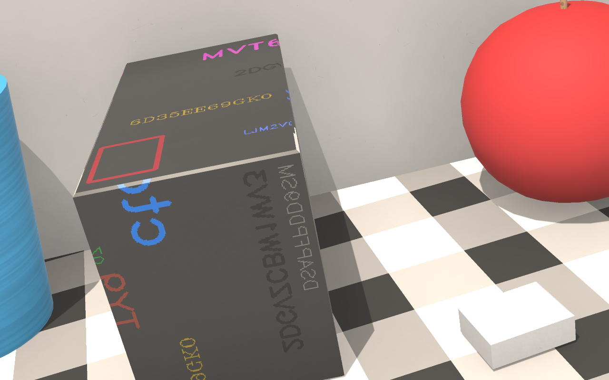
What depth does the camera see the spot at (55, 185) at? About 13.8 inches from the camera.
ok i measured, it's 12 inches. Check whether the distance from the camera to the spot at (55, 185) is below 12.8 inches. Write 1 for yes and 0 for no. 1
